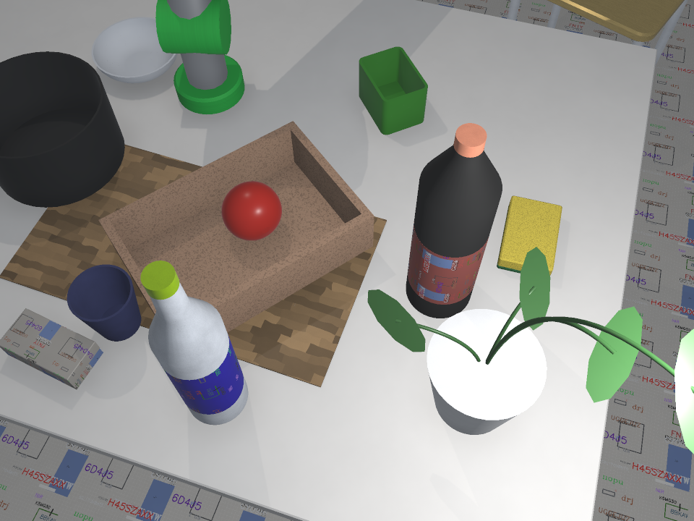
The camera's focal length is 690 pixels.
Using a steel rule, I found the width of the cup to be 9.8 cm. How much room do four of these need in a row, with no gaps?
39.2 cm.

